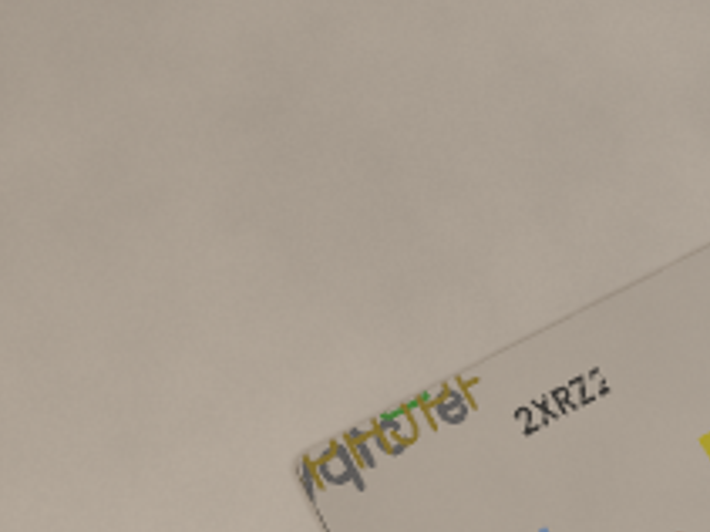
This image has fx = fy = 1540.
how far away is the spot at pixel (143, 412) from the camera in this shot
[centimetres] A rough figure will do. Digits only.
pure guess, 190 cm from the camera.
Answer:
23
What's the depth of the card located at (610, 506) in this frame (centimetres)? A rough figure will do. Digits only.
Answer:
24
